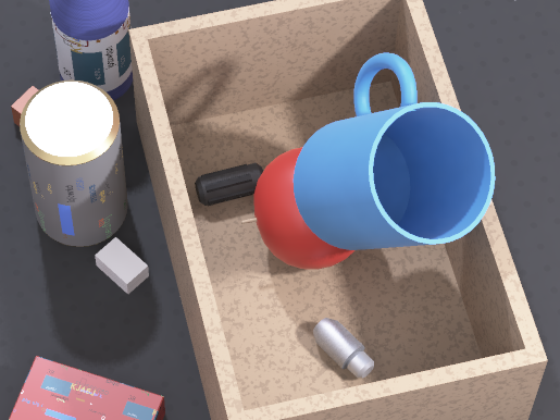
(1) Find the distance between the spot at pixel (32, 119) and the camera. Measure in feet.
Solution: 4.2 feet
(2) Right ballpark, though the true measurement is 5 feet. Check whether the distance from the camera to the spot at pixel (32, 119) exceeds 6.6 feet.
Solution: no
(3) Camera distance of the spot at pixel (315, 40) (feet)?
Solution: 5.3 feet
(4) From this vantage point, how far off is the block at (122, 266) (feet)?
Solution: 5.3 feet
